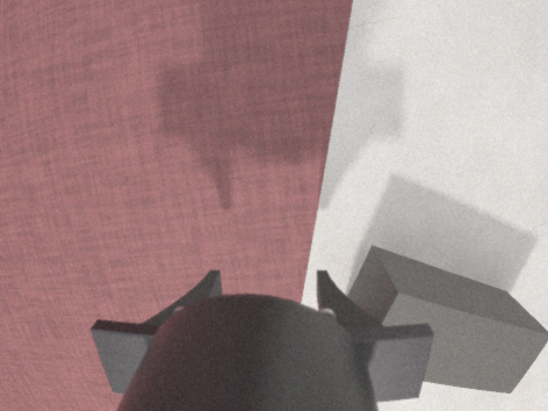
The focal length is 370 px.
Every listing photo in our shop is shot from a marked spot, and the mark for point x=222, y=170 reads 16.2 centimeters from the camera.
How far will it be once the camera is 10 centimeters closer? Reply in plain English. That comes to 6.2 centimeters.
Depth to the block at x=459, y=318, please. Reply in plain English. The camera depth at the block at x=459, y=318 is 12.7 centimeters.
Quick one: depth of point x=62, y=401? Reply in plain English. The z-distance from the camera to point x=62, y=401 is 21.2 centimeters.
